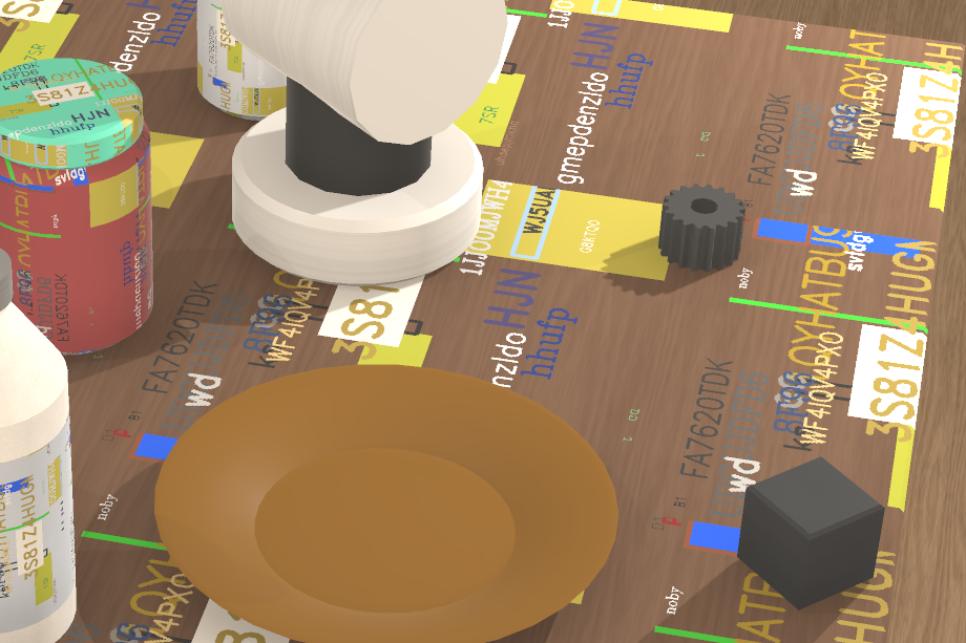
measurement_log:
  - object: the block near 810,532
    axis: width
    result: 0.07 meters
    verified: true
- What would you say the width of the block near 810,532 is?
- 0.07 meters
